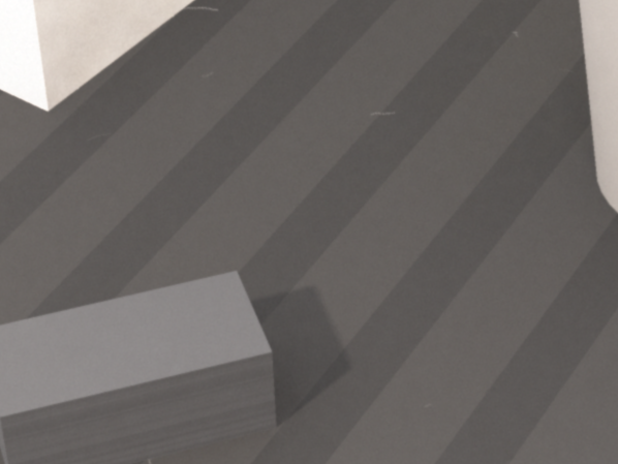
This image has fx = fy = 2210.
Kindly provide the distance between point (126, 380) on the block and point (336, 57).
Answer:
Approximately 16.9 cm.
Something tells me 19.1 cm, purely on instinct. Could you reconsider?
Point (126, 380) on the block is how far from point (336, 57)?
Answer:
Approximately 16.9 cm.
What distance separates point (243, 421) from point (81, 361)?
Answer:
Approximately 4.3 cm.
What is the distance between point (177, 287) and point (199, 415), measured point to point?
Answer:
Approximately 3.3 cm.
